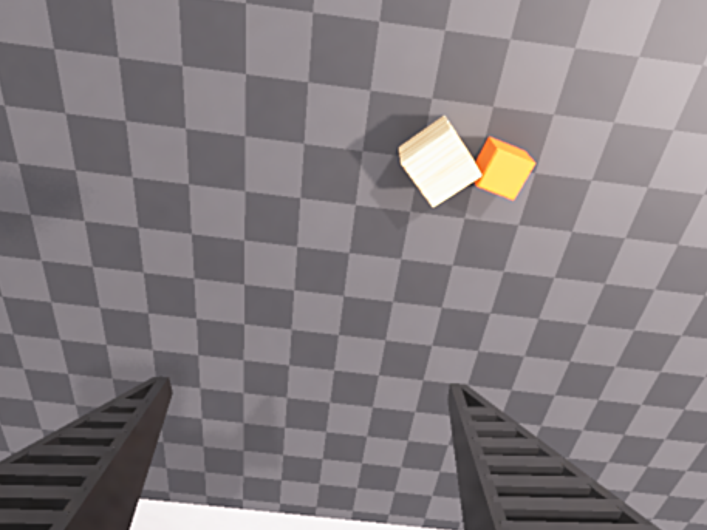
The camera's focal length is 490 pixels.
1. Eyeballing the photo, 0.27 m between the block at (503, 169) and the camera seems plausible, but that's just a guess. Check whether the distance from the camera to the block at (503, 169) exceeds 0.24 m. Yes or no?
No.
